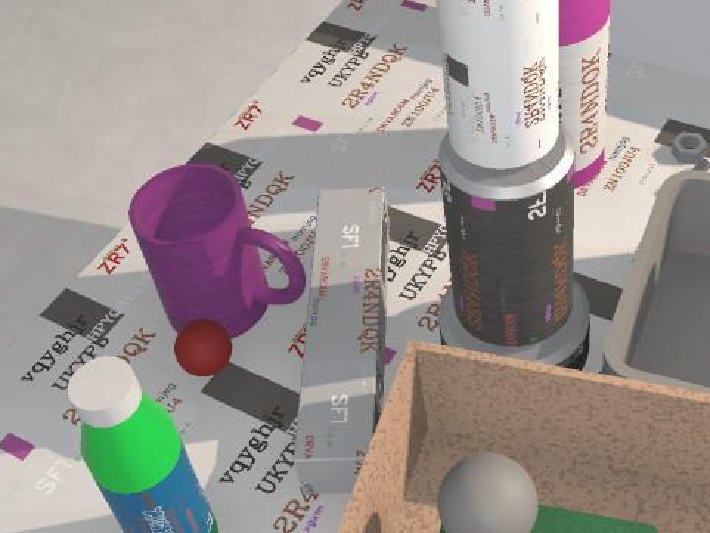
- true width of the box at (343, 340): 4.4 centimetres
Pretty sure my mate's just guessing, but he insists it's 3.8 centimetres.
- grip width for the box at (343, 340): 4.4 centimetres
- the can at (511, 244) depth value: 57 centimetres
